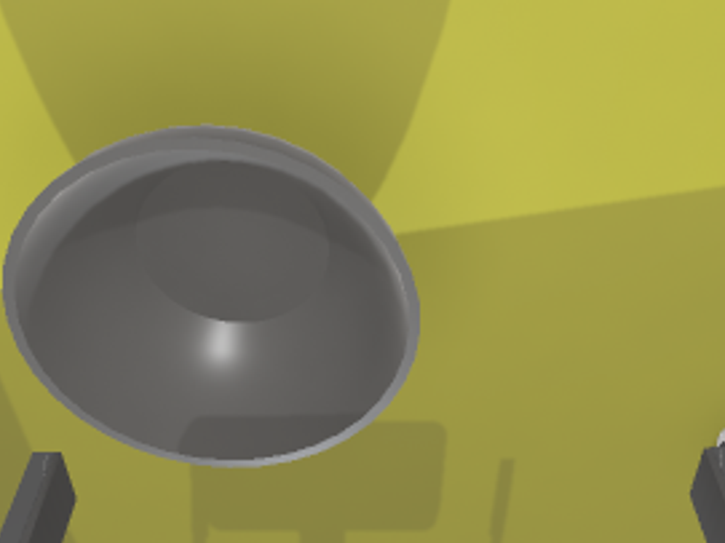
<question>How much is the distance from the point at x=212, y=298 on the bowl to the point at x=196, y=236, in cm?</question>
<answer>2.2 centimeters</answer>
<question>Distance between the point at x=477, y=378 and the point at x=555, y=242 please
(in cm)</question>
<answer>5.7 centimeters</answer>
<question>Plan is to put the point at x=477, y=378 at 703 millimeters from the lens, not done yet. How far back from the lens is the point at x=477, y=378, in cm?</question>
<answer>29.2 centimeters</answer>
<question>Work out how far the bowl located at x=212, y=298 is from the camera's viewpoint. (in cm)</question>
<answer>27 centimeters</answer>
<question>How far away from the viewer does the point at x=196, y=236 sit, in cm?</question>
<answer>25.7 centimeters</answer>
